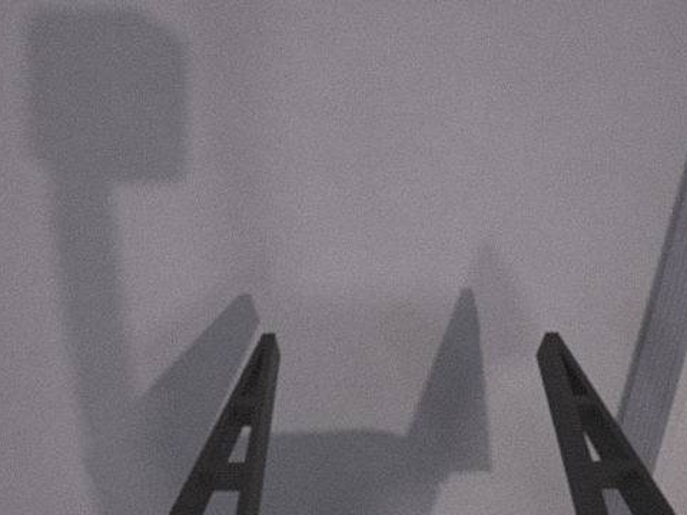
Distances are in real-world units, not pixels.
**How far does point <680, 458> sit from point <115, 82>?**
They're about 24.5 cm apart.

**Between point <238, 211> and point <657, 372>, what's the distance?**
I'd say 15.6 cm.

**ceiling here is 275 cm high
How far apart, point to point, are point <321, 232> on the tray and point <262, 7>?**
7.8 cm

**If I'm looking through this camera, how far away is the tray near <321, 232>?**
That's 17.5 cm.

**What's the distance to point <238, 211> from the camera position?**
It's about 17.4 cm away.

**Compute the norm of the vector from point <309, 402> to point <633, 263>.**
Estimated: 12.8 cm.

